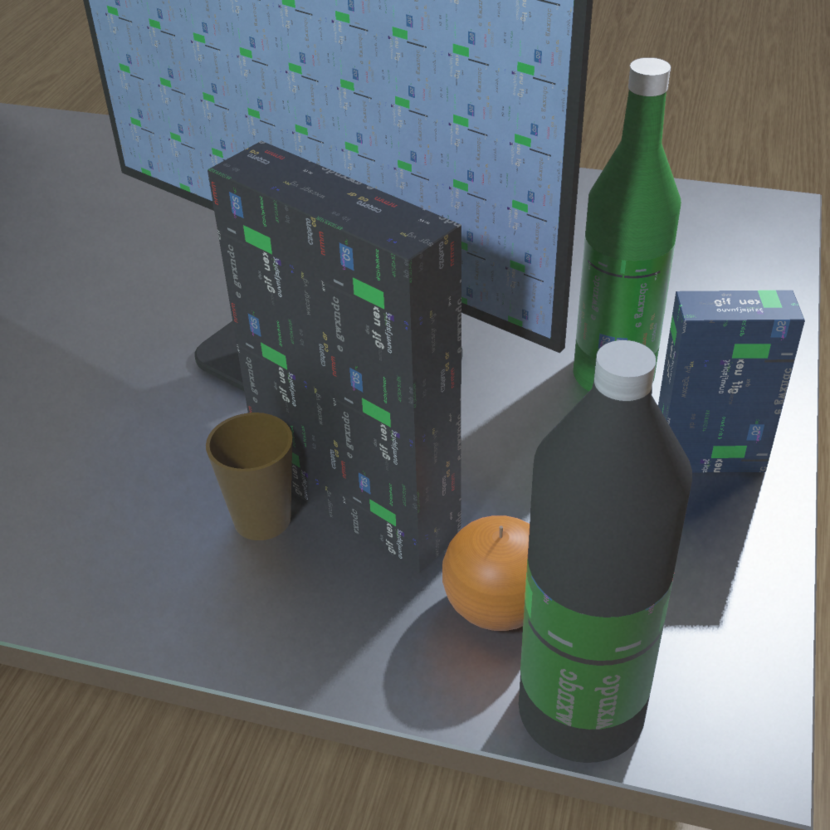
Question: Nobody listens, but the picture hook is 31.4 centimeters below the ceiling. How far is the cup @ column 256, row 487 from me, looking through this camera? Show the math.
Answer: Real size ≈ 5.7 cm
Edges: (216, 476), (290, 476)
Apparent size = 290 - 216 = 74 px
Focal length ≈ 1120 px
Depth = focal length * real size / apparent size = 1120 * 5.7 / 74 = 86.3 cm
